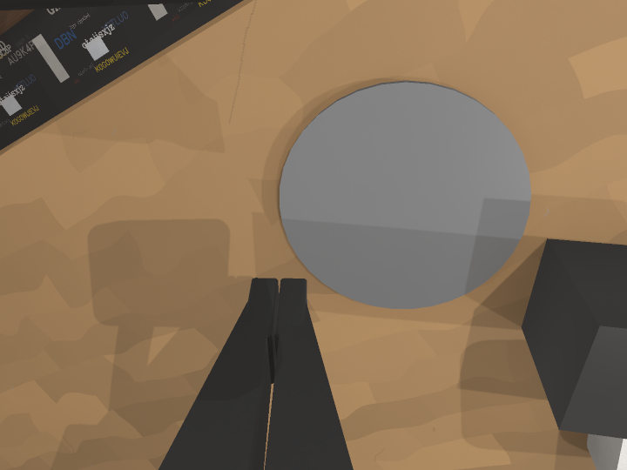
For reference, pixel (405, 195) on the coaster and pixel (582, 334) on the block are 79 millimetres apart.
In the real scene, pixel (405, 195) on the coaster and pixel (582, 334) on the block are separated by 79 millimetres, point to point.
